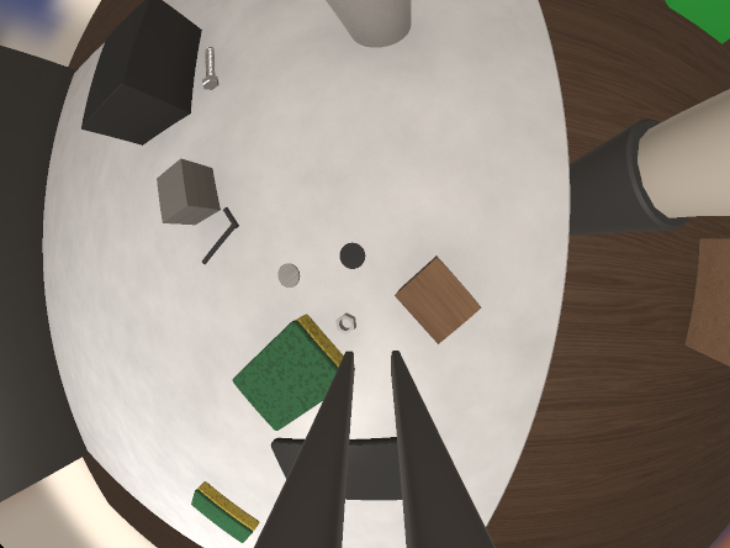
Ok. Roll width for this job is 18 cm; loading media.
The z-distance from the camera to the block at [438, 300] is 16 cm.
